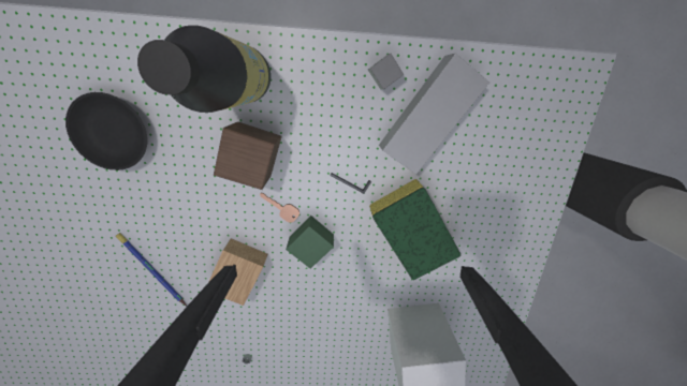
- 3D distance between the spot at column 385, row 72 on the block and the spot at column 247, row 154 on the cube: 166 mm
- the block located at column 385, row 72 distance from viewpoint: 315 mm
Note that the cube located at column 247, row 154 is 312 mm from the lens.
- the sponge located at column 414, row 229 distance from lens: 363 mm
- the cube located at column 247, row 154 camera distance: 312 mm
